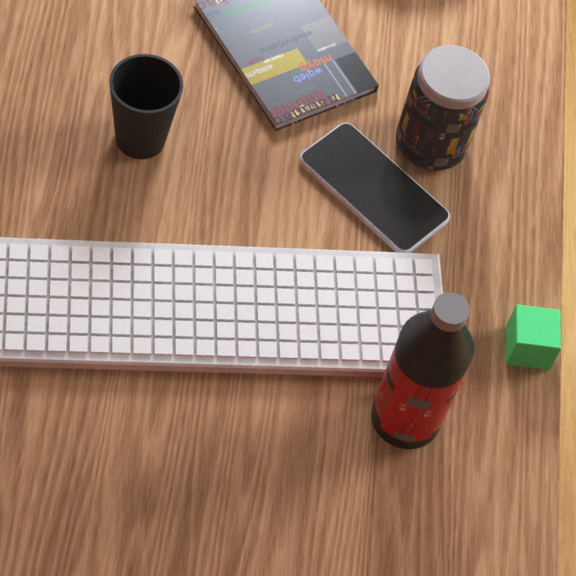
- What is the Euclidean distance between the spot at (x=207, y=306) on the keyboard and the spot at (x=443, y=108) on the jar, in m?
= 0.29
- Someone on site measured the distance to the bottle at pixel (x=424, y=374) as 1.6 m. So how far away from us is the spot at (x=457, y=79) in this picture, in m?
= 1.81
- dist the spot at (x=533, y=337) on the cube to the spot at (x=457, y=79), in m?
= 0.27
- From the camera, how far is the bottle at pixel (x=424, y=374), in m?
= 1.6
